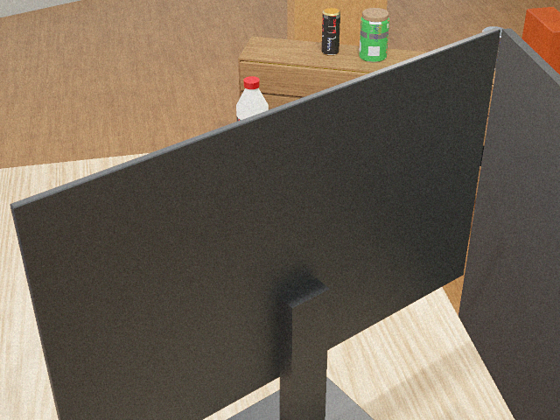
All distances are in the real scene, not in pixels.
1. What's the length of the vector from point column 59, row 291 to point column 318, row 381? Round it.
The 3D distance between point column 59, row 291 and point column 318, row 381 comes to 0.4 m.
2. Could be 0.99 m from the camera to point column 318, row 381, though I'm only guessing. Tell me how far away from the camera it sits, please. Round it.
The distance from the camera to point column 318, row 381 is 1.07 m.
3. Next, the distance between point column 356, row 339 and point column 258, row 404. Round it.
Taking depth into account, point column 356, row 339 and point column 258, row 404 are 0.2 m apart.
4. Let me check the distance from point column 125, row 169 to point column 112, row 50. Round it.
The vector from point column 125, row 169 to point column 112, row 50 has a length of 3.22 m.
